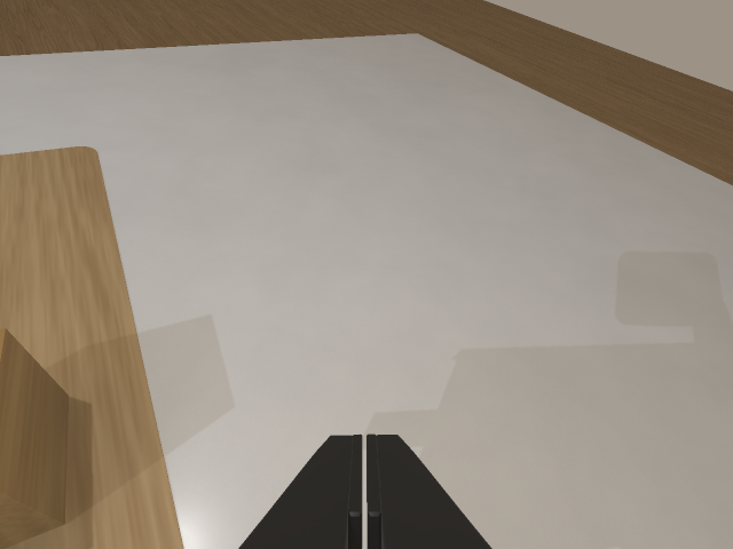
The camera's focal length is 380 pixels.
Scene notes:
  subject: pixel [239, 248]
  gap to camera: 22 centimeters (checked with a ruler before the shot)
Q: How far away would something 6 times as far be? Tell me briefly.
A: It works out to 132 centimeters.
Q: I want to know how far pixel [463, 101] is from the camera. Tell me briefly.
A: It's 42.9 centimeters away.
